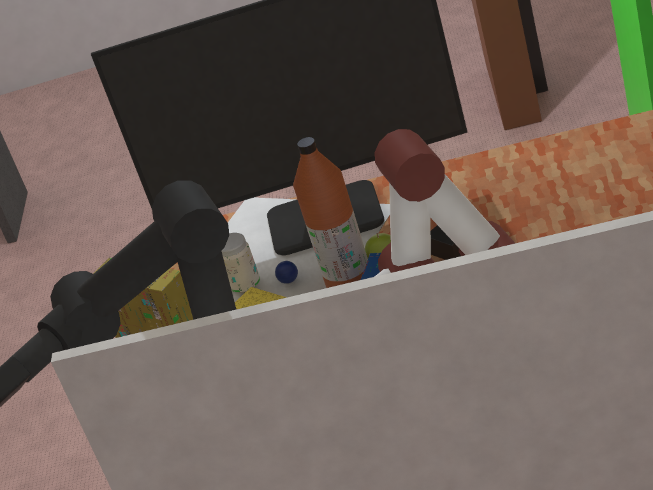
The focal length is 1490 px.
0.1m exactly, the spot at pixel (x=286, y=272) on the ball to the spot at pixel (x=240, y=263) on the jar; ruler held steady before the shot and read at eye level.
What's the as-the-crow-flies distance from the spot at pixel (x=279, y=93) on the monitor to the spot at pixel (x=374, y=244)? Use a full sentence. From the spot at pixel (x=279, y=93) on the monitor to the spot at pixel (x=374, y=244) it is 0.38m.
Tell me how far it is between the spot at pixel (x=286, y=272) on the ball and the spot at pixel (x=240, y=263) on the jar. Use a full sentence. The Euclidean distance from the spot at pixel (x=286, y=272) on the ball to the spot at pixel (x=240, y=263) on the jar measures 0.1m.
